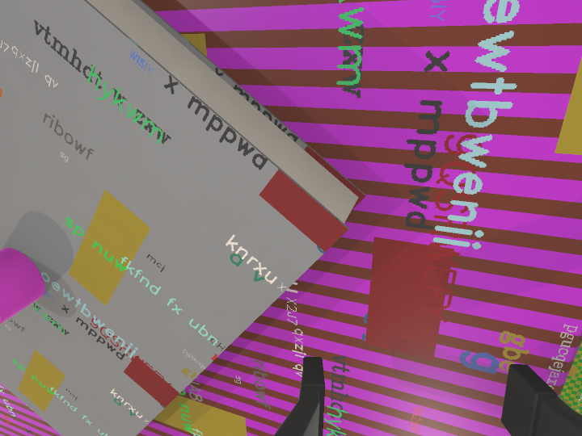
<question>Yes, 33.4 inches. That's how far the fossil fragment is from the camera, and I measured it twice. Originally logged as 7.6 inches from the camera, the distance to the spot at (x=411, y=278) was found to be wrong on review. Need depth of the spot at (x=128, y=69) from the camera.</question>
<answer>~4.5 inches.</answer>
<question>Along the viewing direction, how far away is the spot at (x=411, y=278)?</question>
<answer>~5.5 inches.</answer>
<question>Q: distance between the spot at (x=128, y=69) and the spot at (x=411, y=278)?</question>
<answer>~4.5 inches.</answer>
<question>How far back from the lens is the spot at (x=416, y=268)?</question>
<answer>~5.4 inches.</answer>
